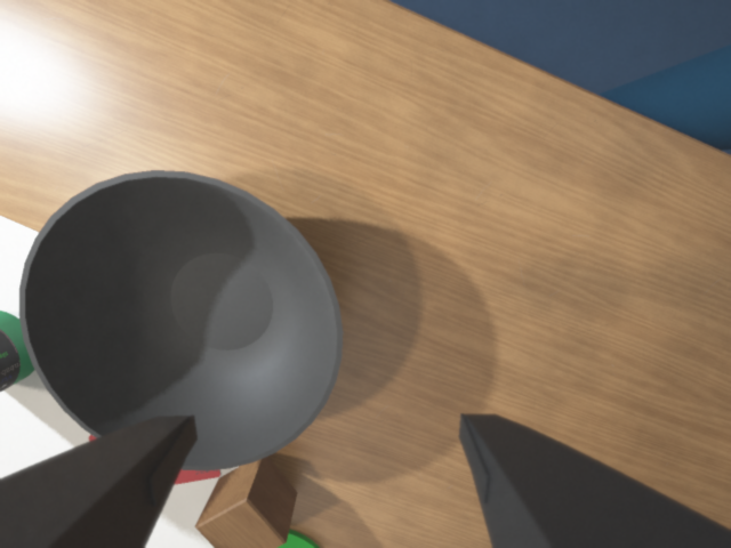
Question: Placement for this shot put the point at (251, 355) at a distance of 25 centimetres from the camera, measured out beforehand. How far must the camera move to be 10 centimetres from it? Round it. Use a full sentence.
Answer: Going by the figure you gave, it's 15 centimetres.

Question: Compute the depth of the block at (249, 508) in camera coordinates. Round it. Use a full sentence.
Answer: The z-distance from the camera to the block at (249, 508) is 24 centimetres.

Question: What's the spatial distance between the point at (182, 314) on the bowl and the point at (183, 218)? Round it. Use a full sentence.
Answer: The segment joining the point at (182, 314) on the bowl and the point at (183, 218) has a length of 7 centimetres.

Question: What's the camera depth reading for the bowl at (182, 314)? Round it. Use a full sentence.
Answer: Seen from the camera, the bowl at (182, 314) lies at a depth of 24 centimetres.

